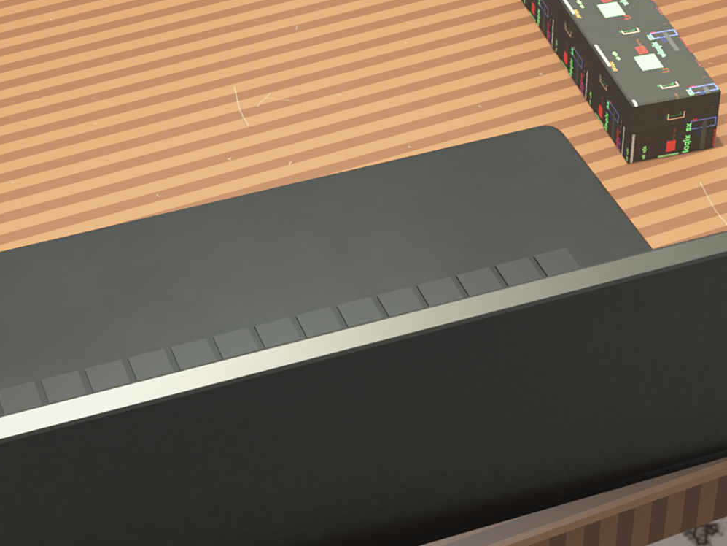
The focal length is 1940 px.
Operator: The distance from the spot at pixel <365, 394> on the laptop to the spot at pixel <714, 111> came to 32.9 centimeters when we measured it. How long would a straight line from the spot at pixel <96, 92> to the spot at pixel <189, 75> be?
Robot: Straight line: 4 centimeters.
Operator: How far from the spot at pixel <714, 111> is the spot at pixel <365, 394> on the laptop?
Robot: That's given as 32.9 centimeters.
